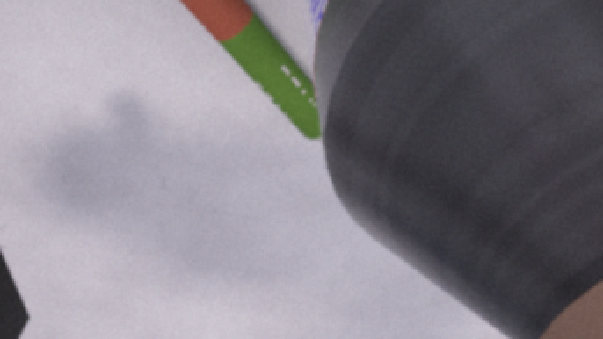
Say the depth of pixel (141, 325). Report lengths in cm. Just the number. 24.9
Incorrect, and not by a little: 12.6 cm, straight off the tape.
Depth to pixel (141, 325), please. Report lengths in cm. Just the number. 12.6
